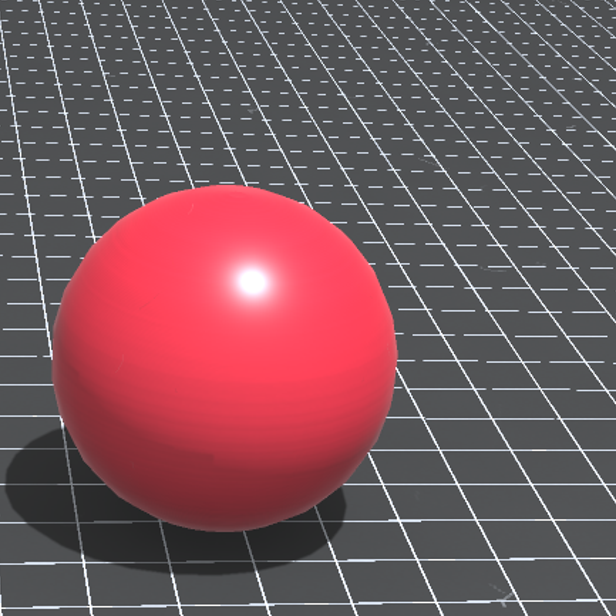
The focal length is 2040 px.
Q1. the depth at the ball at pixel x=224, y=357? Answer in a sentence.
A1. The ball at pixel x=224, y=357 has a depth from the camera of 305 millimetres.

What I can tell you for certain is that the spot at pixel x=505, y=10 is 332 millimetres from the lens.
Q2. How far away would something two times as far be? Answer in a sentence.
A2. That comes to 664 millimetres.

